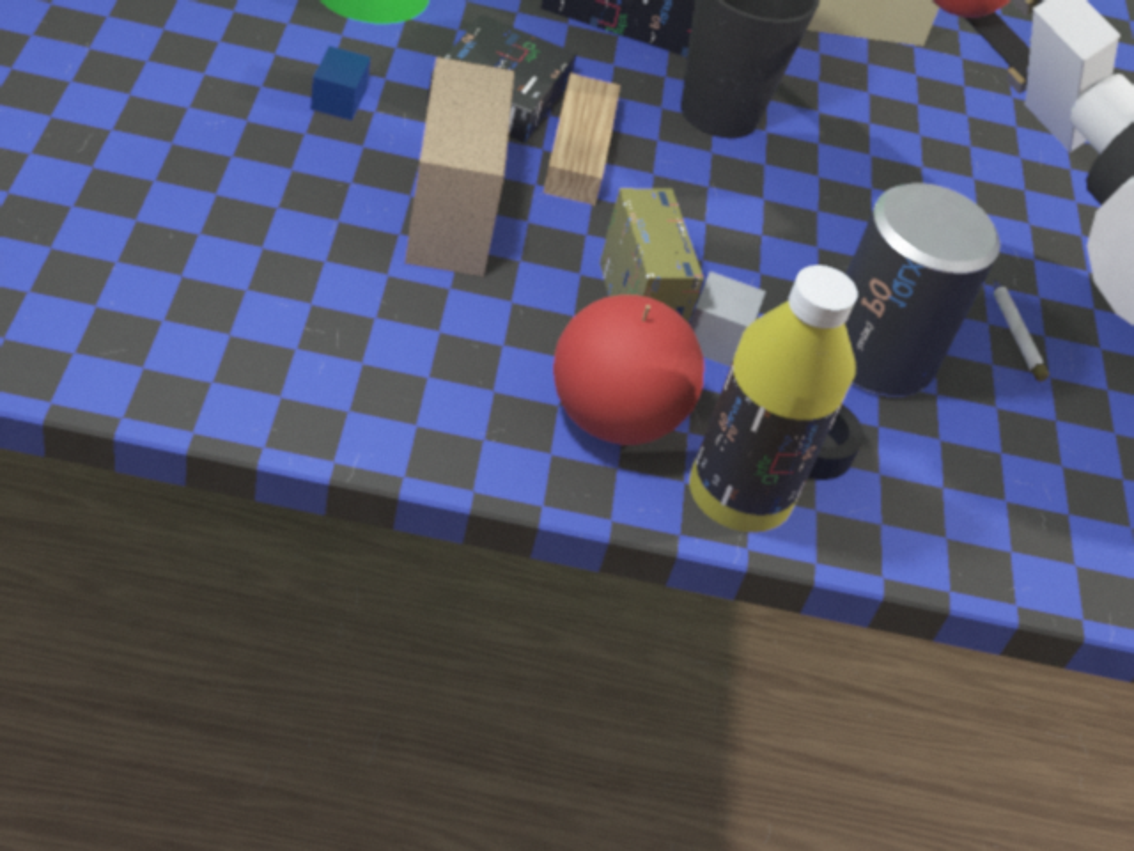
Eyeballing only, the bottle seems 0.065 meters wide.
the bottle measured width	0.057 meters
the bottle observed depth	0.797 meters
